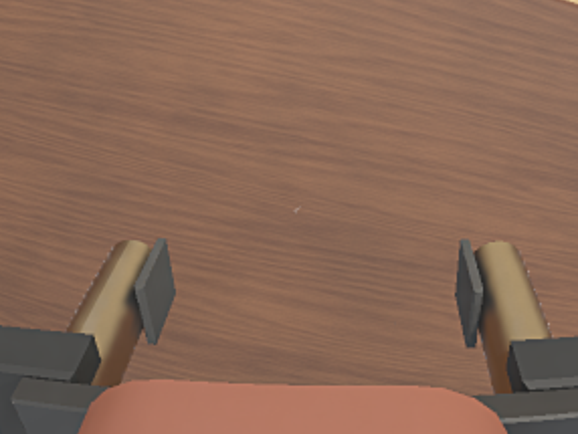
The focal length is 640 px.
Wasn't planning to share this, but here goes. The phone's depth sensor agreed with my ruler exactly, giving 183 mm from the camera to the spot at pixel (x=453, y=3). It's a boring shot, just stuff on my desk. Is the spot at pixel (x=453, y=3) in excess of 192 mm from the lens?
No
